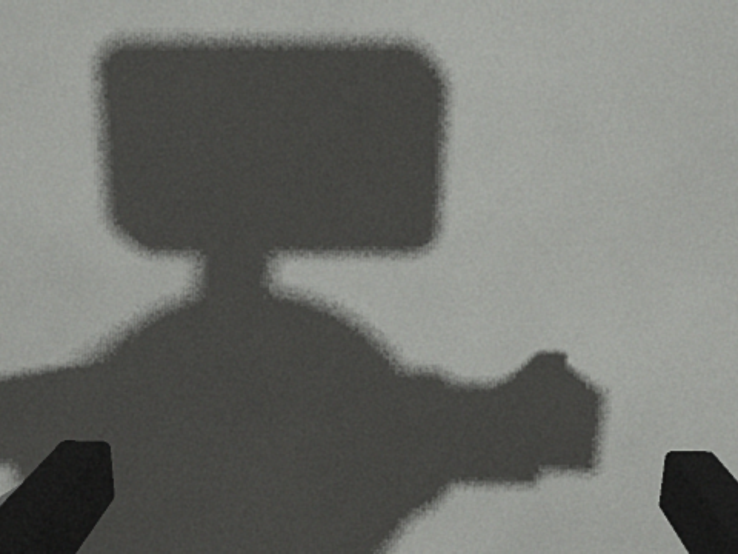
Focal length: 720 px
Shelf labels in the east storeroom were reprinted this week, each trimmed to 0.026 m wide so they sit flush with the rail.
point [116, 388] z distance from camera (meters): 0.16
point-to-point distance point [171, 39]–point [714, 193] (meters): 0.11
